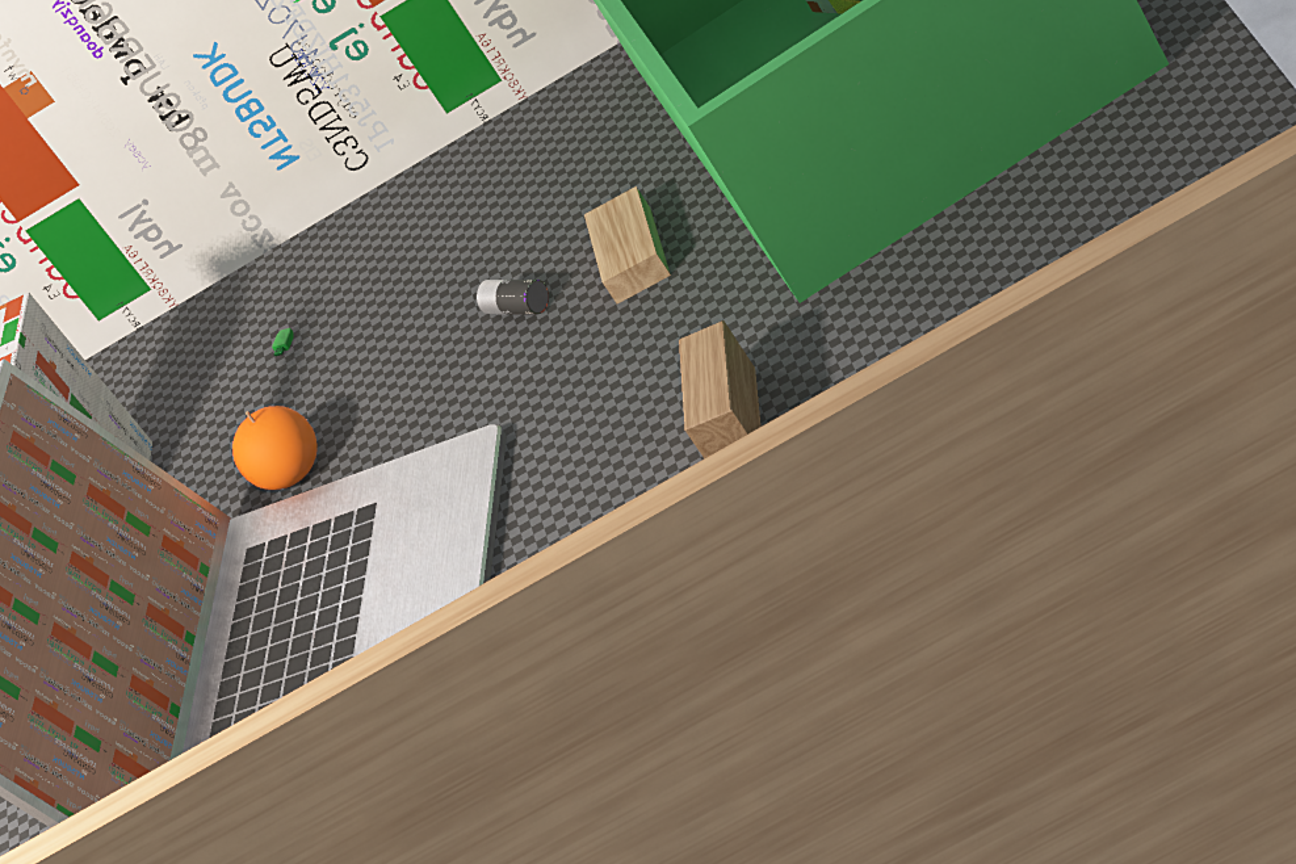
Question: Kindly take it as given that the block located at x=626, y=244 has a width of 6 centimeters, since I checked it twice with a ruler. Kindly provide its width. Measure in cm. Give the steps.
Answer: Real size ≈ 6.0 cm (as stated)
So the width is 6.0 cm.
